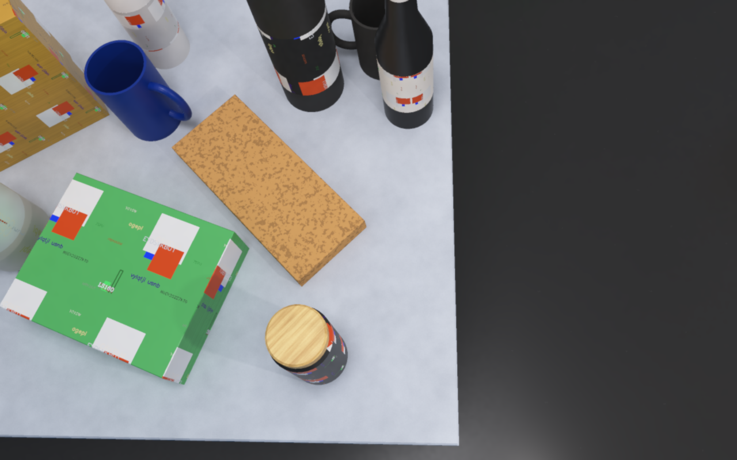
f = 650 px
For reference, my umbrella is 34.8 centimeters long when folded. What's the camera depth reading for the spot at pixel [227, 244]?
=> Approx. 69.5 centimeters.
